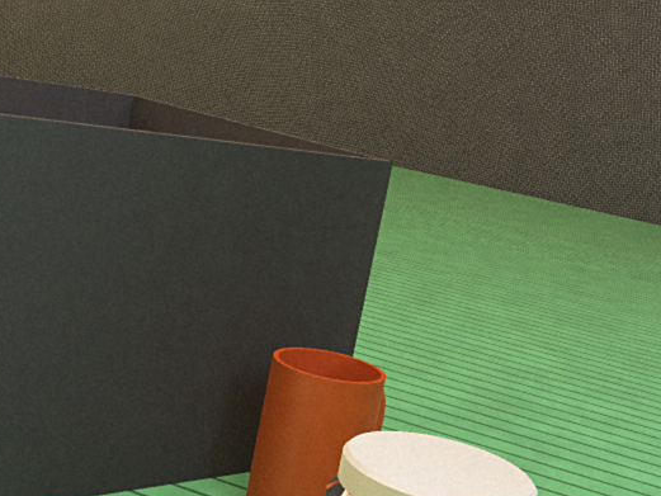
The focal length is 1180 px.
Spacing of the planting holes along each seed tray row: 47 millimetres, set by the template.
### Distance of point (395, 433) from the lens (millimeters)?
About 519 millimetres.

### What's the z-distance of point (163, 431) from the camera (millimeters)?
About 728 millimetres.

